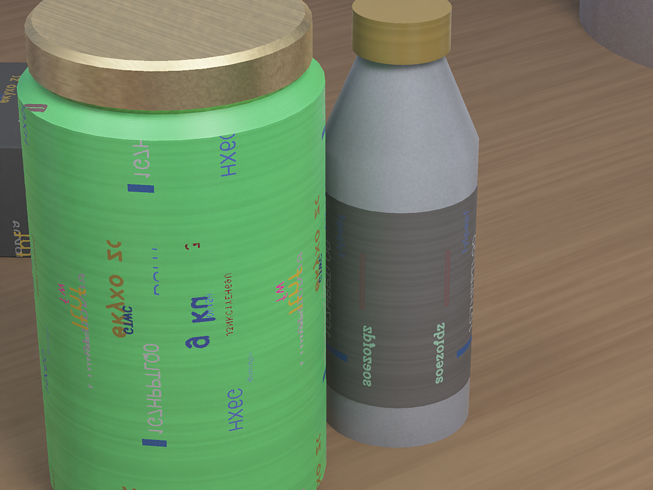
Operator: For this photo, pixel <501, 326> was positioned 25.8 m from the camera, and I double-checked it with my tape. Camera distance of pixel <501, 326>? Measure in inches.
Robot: It looks closer to 25.8 inches, so I'd double-check that 25.8 m.
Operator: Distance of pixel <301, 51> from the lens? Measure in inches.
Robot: 19.3 inches.
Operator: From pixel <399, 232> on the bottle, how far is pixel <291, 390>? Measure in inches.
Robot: 2.4 inches.
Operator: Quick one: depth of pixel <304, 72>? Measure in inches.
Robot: 19.5 inches.
